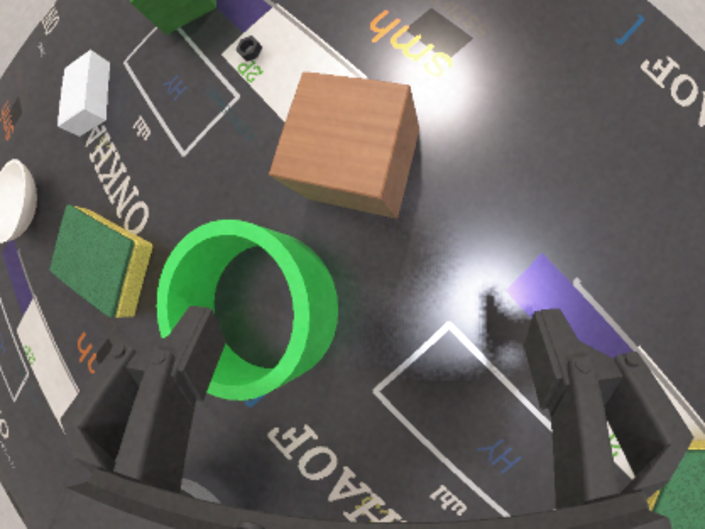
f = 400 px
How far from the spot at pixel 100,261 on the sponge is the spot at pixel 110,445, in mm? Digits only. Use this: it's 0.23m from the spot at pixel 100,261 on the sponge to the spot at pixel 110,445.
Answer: 230
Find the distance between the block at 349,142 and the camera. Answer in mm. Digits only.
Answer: 208
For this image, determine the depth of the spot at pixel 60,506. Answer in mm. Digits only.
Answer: 68
